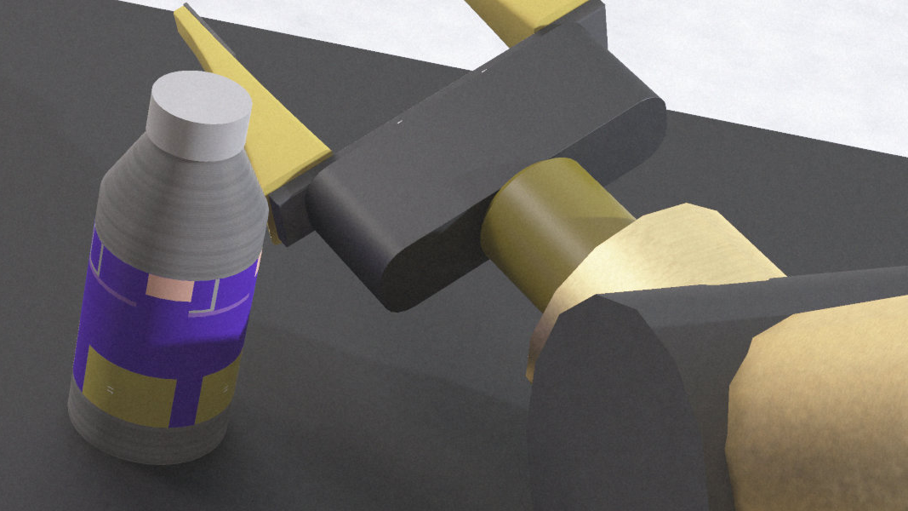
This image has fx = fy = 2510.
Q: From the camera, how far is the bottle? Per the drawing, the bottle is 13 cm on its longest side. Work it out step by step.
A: Physical size = 13.0 cm (given)
Opposite edges: (140, 463), (205, 71)
Size in pixels = √((205 - 140)² + (463 - 71)²) = 397 px
Distance from the camera = focal length · physical size / size in pixels = 2510 · 13.0 / 397 = 82.2 cm
